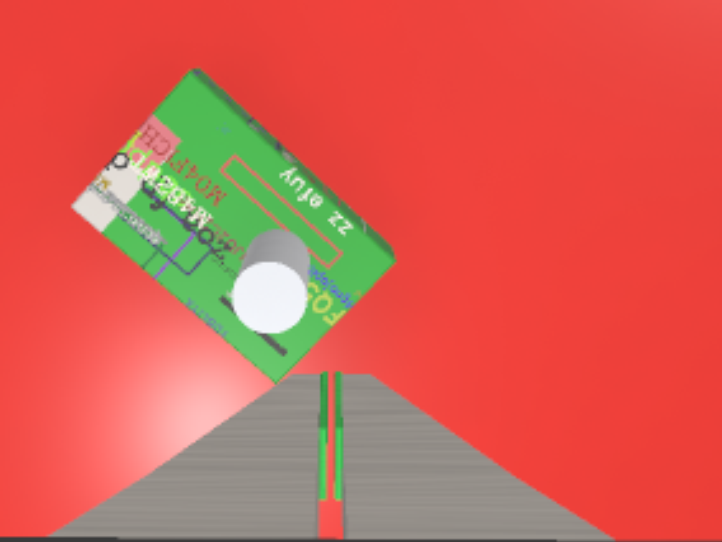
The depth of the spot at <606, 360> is 37.6 centimetres.
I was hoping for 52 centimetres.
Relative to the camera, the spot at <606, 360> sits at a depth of 37.6 centimetres.
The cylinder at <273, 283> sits 28.6 centimetres from the camera.
